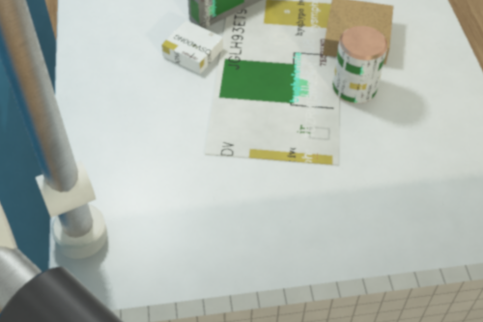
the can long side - 12.5 centimetres
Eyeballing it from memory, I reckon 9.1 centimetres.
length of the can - 12.5 centimetres
